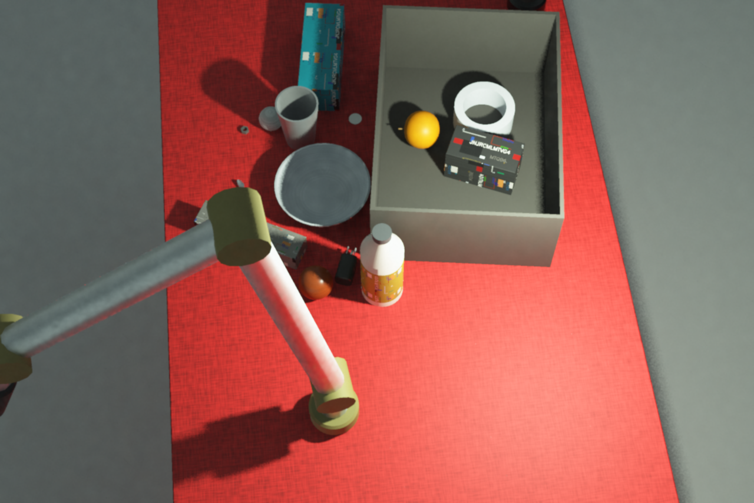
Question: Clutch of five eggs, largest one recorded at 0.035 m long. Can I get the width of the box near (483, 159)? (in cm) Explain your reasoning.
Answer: Depth ~ 196.6 cm
Endpoints: (447, 149), (518, 169)
Apparent size = sqrt((518 - 447)**2 + (169 - 149)**2) = 74 px
Focal length ~ 1170 px
Real size = depth * apparent size / focal length = 196.6 * 74 / 1170 = 12.4 cm
